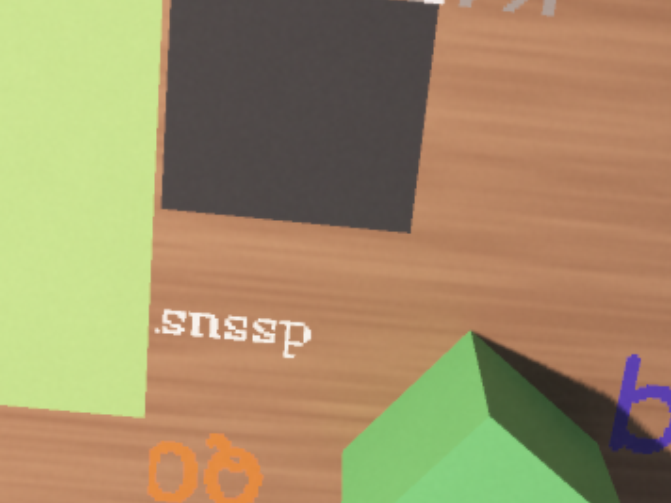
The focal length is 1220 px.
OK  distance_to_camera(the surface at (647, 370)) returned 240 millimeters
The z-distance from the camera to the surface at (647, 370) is 240 millimeters.
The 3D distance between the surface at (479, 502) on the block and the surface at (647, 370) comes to 52 millimeters.
